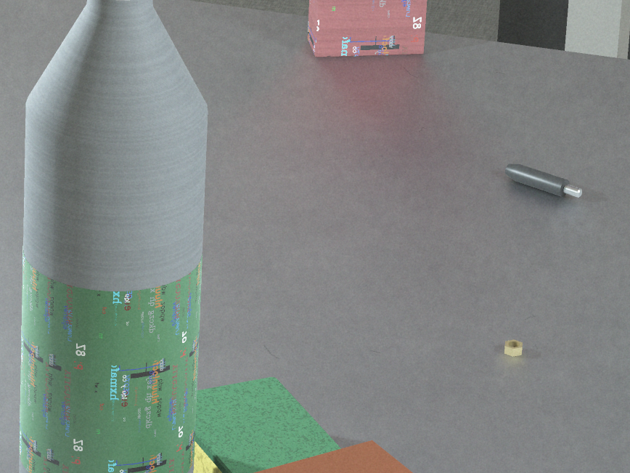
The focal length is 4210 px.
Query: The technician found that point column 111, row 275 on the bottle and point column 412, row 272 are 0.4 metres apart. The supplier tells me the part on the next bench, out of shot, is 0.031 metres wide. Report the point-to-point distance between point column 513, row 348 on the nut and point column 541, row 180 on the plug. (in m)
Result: 0.2
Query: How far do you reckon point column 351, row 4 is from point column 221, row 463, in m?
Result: 0.6
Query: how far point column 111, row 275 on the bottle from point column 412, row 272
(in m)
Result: 0.4
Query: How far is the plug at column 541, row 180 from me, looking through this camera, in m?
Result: 2.5
